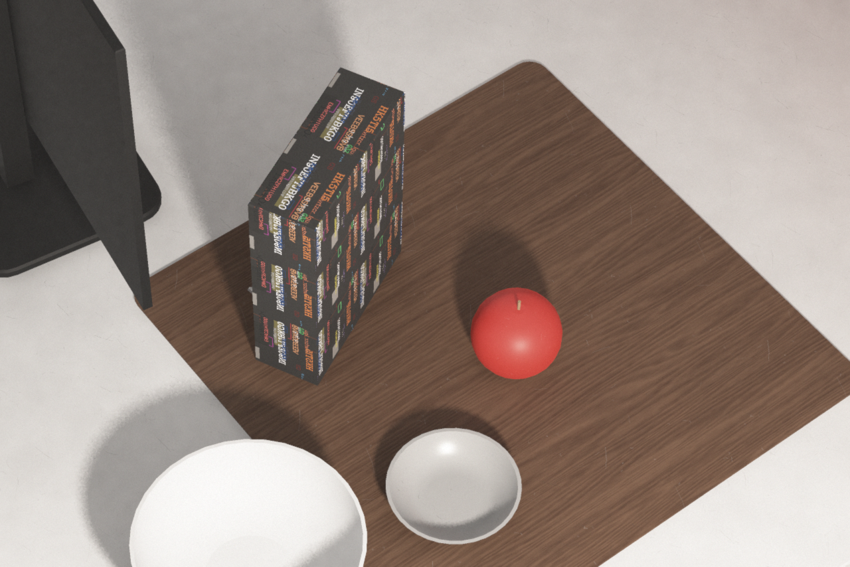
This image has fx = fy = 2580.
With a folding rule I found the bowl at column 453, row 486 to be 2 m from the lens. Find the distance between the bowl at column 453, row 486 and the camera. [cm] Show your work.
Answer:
Depth ≈ 200.0 cm, as given
No estimate is needed, so the answer is 200.0 cm.
